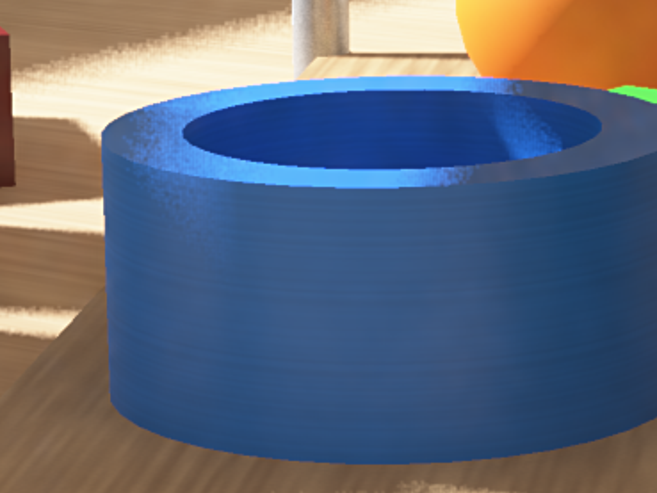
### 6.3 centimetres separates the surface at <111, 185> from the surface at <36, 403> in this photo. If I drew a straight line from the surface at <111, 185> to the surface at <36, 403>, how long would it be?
6.3 centimetres

